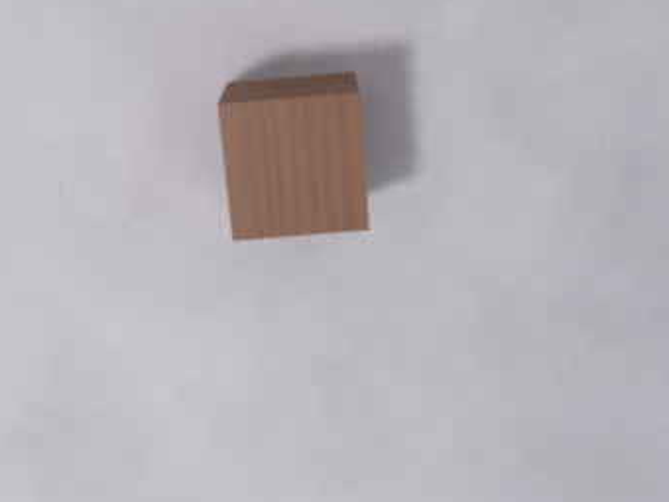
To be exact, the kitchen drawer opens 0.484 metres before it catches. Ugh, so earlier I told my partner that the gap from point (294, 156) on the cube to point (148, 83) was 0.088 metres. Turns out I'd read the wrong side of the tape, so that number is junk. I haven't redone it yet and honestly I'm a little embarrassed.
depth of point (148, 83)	0.428 metres
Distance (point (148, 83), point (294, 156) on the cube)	0.077 metres
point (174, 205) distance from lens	0.442 metres
